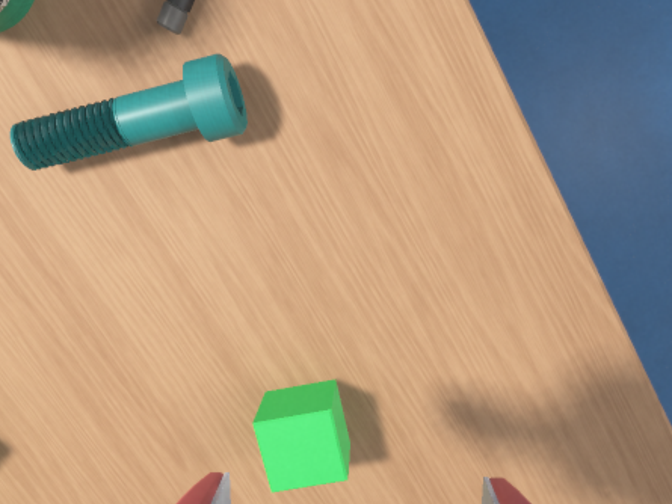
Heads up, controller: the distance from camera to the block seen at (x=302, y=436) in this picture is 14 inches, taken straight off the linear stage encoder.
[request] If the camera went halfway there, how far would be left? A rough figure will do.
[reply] 7 inches
